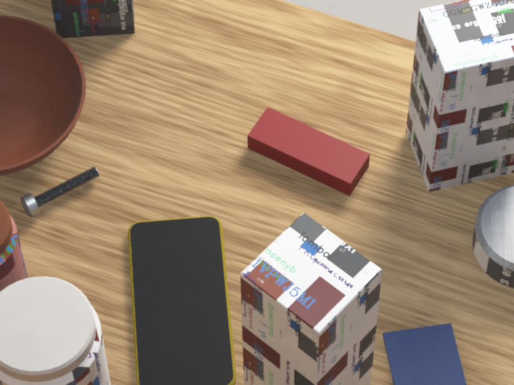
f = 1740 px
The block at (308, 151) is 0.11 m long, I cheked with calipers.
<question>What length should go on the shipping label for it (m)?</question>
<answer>0.11 m.</answer>
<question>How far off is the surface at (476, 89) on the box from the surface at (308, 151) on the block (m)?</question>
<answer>~0.19 m.</answer>
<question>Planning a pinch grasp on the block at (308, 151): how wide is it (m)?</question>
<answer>~0.04 m.</answer>
